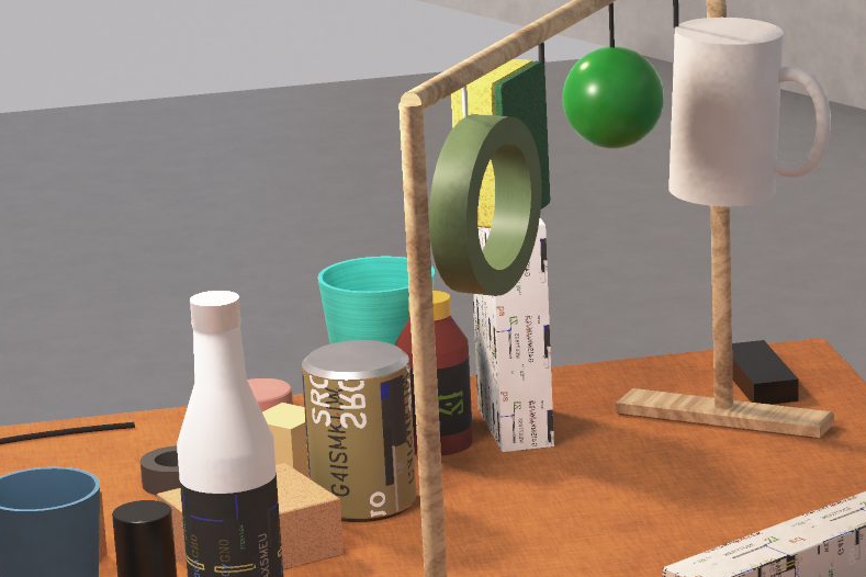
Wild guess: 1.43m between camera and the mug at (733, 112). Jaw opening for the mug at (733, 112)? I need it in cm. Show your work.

Distance from the camera ≈ 218.2 cm
Edge pixels: (671, 109), (829, 115)
Size in the image = √((829 − 671)² + (115 − 109)²) = 158 px
Focal length ≈ 3210 px
True size = distance from the camera × size in the image / focal length = 218.2 × 158 / 3210 = 10.7 cm
